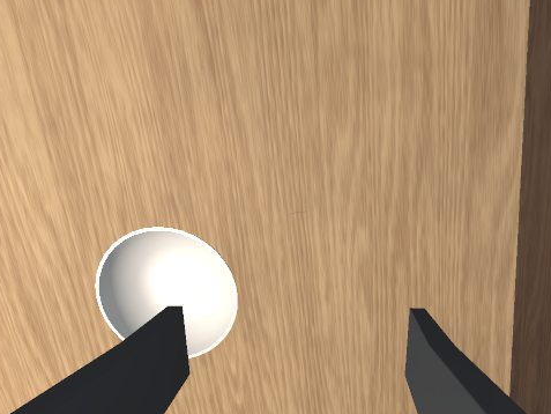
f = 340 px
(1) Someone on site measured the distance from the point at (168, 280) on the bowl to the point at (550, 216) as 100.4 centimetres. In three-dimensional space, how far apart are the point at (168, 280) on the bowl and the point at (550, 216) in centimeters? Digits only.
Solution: 100.4
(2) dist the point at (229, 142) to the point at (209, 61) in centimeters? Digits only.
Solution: 5.6
